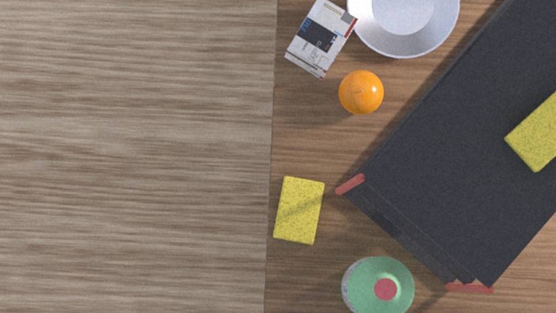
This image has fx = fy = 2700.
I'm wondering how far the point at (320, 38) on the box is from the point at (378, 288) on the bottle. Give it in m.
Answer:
0.4 m
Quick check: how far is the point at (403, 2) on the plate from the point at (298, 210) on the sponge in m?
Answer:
0.3 m
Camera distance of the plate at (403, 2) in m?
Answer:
3.9 m
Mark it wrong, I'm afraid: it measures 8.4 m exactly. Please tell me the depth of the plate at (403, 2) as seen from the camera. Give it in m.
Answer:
8.4 m
